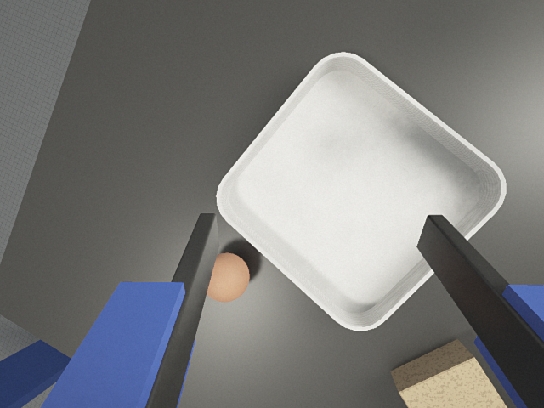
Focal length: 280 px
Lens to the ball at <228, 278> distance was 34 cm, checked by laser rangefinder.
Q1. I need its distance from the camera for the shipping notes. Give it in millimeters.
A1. 340mm

